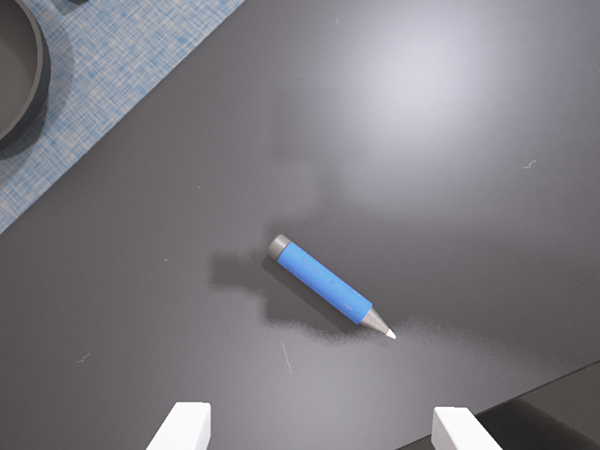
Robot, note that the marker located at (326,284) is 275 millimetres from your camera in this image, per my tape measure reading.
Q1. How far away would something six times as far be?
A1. 1650 millimetres

